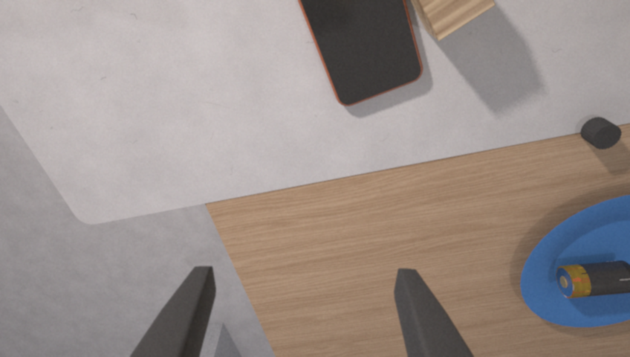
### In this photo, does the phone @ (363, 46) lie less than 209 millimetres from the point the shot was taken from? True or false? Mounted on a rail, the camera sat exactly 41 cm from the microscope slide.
False.

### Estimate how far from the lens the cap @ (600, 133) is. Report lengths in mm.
321 millimetres, roughly.

